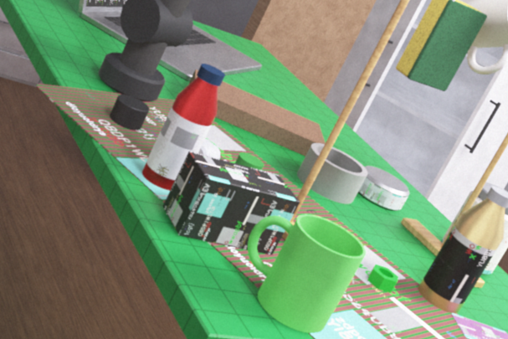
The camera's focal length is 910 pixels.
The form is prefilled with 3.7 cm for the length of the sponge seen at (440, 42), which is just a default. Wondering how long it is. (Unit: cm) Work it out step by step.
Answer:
Distance ≈ 109.1 cm
Endpoints: (419, 82), (462, 2)
Size in the image = √((462 - 419)² + (82 - 2)²) = 91 px
Physical size = distance · size in the image / focal length = 109.1 · 91 / 910 = 10.9 cm
